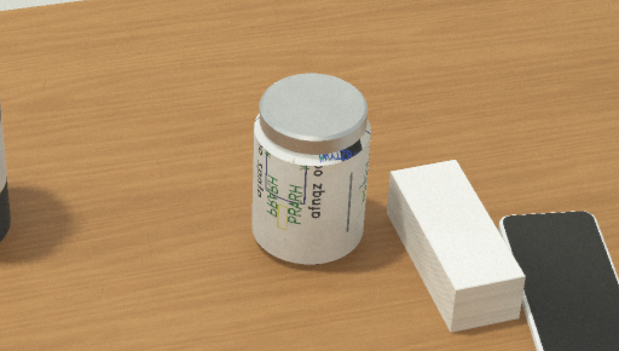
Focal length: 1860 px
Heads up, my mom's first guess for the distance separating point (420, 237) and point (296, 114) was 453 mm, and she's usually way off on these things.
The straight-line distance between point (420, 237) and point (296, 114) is 120 mm.
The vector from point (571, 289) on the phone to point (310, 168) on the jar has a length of 195 mm.
